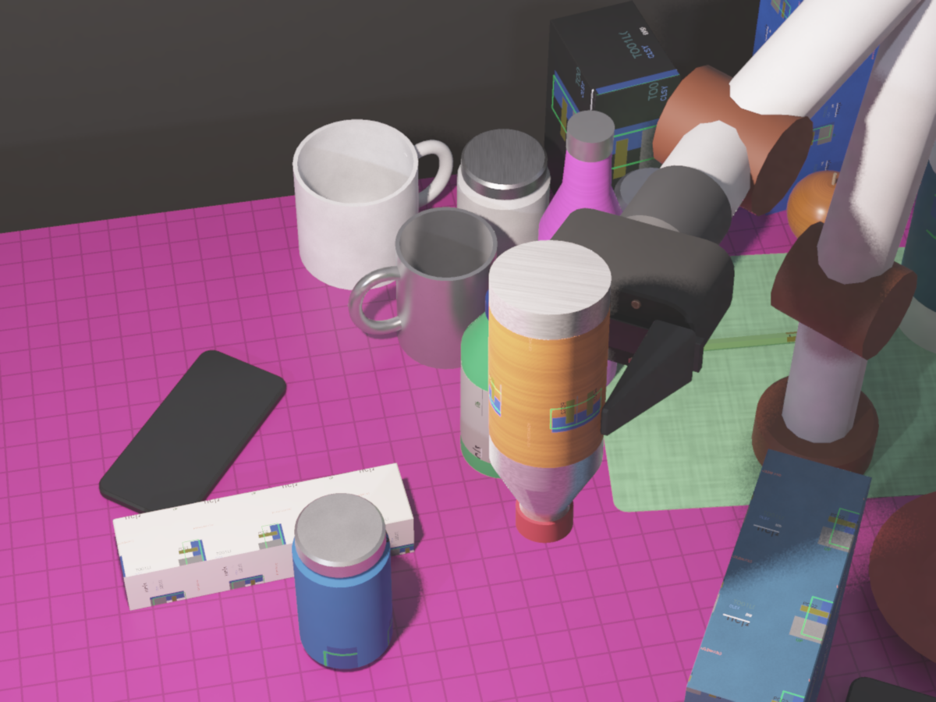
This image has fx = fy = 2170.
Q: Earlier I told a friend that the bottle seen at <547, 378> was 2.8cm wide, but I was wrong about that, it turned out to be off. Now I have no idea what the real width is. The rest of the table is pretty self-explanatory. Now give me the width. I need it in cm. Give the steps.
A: Depth ≈ 104.9 cm
Edge pixels: (489, 391), (605, 391)
Apparent size = 605 − 489 = 116 px
Physical size = depth × apparent size ÷ focal length = 104.9 × 116 ÷ 2170 = 5.6 cm
